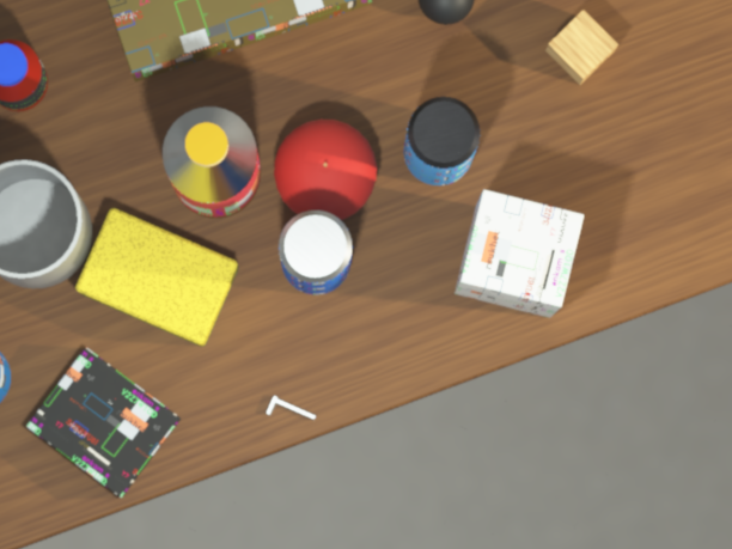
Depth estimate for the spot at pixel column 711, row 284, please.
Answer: 265 centimeters
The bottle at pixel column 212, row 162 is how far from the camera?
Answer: 244 centimeters
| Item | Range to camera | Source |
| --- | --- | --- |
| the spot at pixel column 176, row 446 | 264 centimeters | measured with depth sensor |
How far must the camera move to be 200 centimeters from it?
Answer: 64 centimeters
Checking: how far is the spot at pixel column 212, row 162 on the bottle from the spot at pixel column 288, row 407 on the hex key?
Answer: 27 centimeters
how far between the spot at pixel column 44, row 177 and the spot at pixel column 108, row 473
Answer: 23 centimeters
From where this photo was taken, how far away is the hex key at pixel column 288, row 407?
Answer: 264 centimeters
